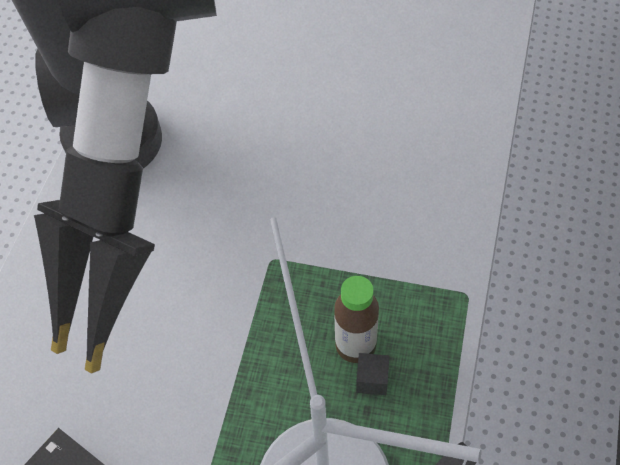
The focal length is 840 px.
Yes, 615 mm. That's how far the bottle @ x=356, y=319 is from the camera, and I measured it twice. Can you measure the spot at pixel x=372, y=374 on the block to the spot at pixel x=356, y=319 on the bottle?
roughly 57 mm
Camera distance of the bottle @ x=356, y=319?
615 mm
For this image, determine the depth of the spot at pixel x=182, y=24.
roughly 883 mm
